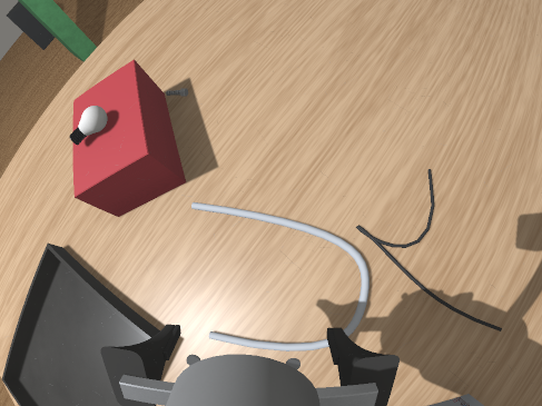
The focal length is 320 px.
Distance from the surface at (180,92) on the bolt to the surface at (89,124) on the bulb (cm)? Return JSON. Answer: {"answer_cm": 13}
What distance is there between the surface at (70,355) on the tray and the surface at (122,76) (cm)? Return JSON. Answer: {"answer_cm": 32}
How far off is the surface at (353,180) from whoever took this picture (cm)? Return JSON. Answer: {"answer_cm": 27}
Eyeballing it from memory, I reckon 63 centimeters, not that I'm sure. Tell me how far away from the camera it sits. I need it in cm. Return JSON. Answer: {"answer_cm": 27}
